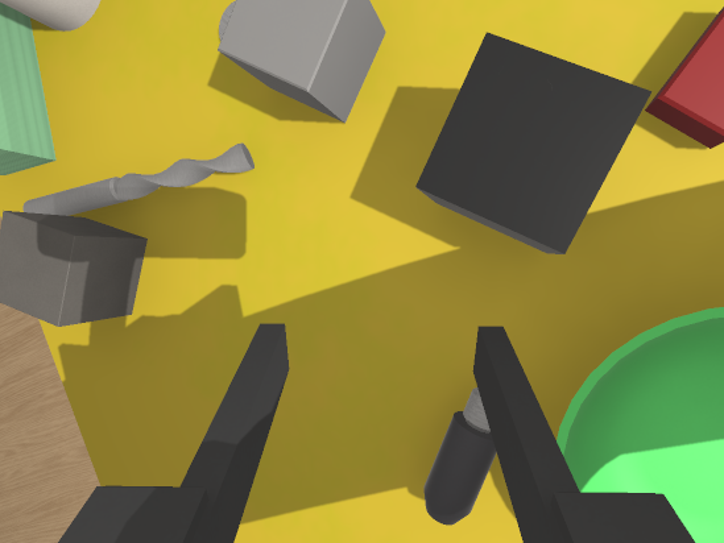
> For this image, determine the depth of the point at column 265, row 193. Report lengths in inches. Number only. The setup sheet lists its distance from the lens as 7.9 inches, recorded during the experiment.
7.9
